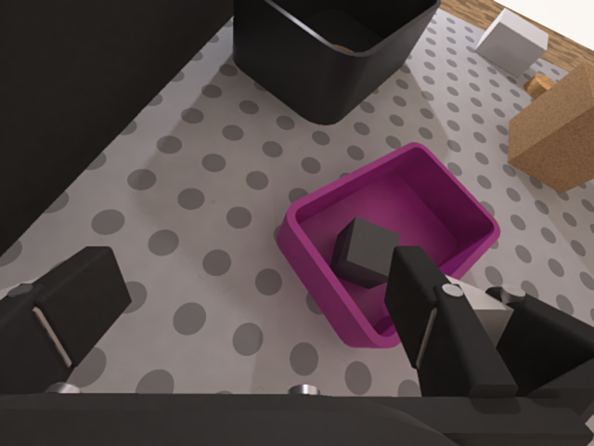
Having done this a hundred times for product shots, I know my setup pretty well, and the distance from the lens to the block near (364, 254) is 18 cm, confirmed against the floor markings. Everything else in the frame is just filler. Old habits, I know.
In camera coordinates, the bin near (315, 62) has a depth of 23.2 cm.
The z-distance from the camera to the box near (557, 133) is 29.5 cm.
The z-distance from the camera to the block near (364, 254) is 18 cm.
